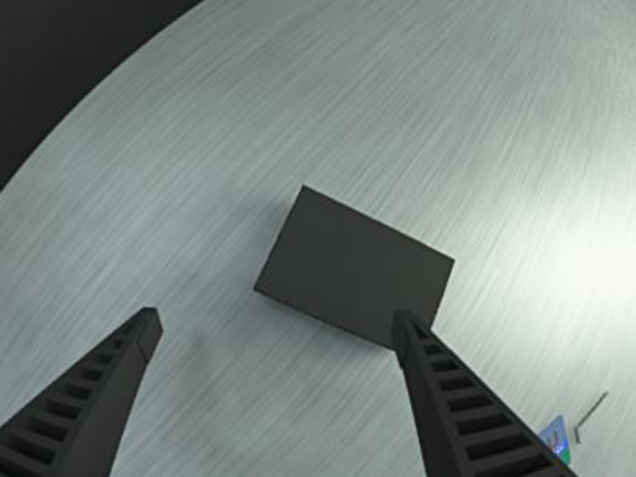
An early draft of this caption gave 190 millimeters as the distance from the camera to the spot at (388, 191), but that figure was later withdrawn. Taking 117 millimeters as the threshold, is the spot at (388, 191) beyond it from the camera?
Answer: yes
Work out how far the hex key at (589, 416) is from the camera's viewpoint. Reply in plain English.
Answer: Looks like 185 millimeters.
